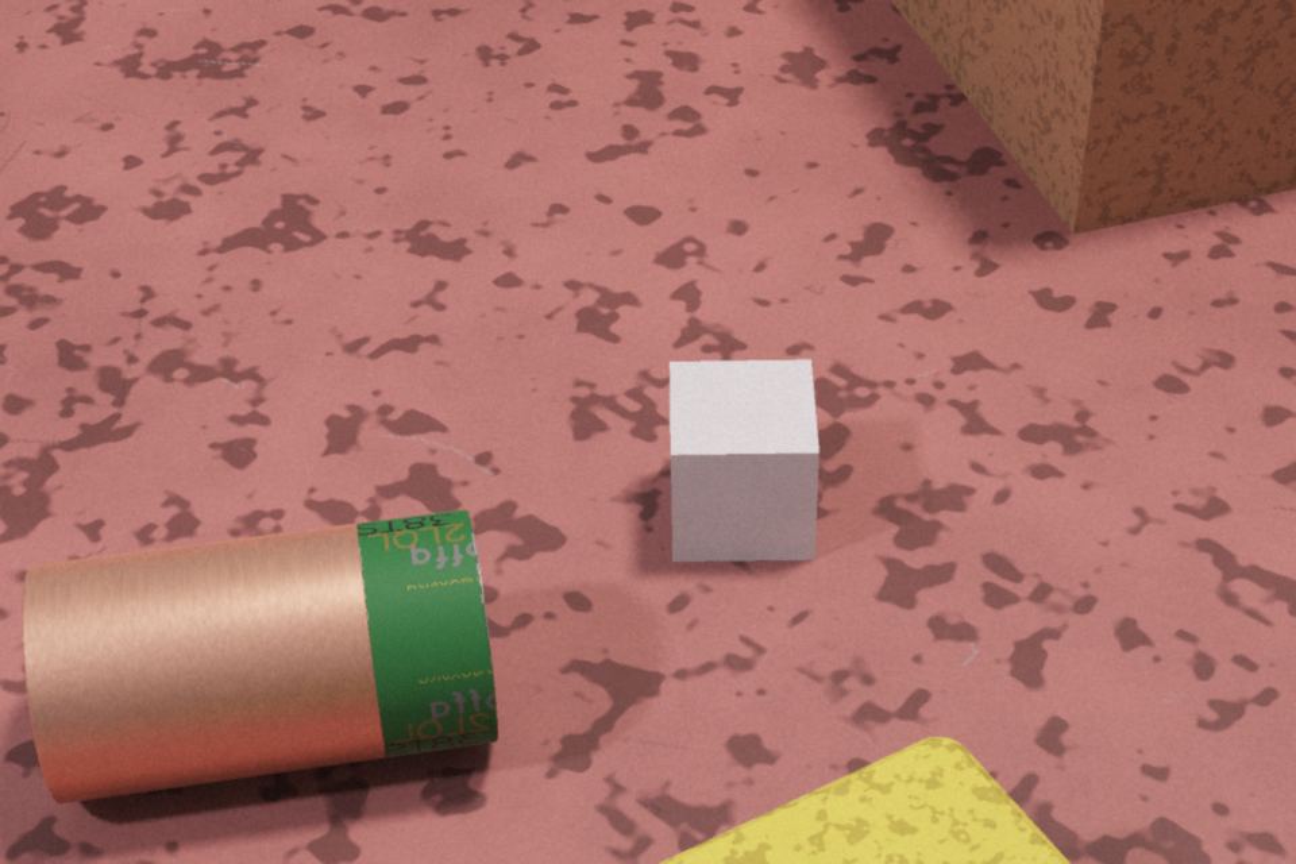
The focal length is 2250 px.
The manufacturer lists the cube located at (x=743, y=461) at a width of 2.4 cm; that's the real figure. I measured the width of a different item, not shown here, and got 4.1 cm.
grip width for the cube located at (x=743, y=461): 2.4 cm.
